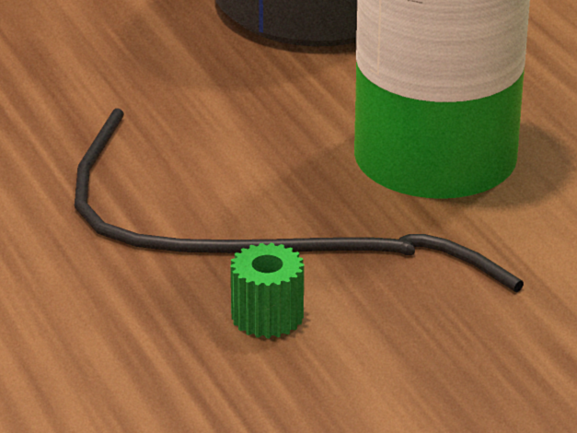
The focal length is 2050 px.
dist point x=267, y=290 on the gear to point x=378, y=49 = 11 centimeters
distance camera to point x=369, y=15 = 70 centimeters
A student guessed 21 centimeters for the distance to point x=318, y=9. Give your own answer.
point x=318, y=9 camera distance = 80 centimeters
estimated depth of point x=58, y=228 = 71 centimeters
